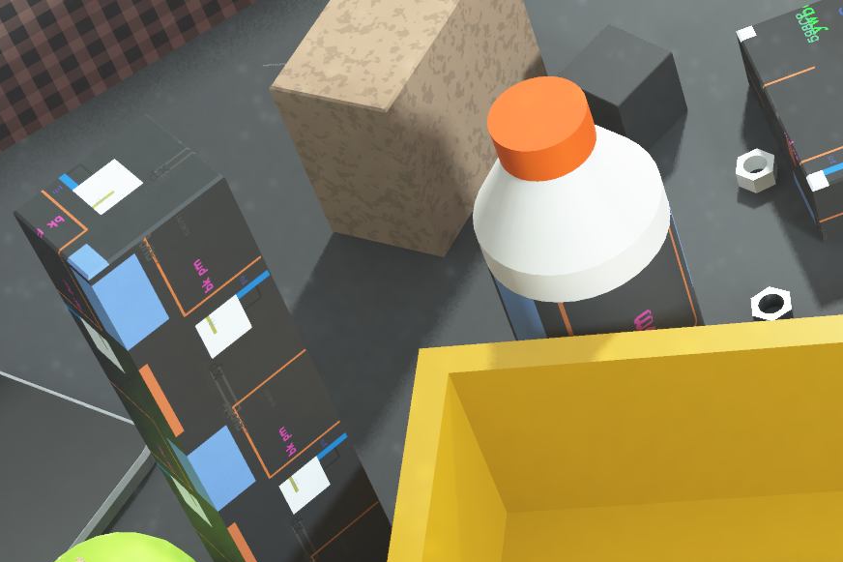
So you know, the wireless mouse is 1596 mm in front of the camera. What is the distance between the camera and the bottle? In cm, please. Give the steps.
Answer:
Actual size ≈ 5.8 cm
Edge pixels: (479, 242), (663, 188)
Size in the image = √((663 − 479)² + (242 − 188)²) = 192 px
Focal length ≈ 2690 px
Distance from the camera = focal length × actual size / size in the image = 2690 × 5.8 / 192 = 81.3 cm
